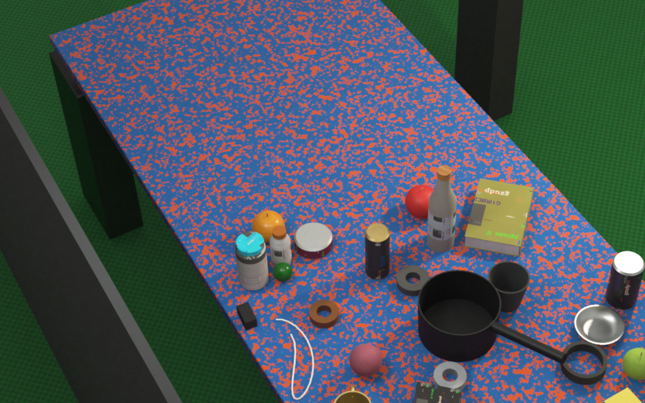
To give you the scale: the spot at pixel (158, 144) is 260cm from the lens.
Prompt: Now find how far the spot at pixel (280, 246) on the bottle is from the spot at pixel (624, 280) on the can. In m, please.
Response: 0.6

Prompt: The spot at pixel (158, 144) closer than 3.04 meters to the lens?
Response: yes

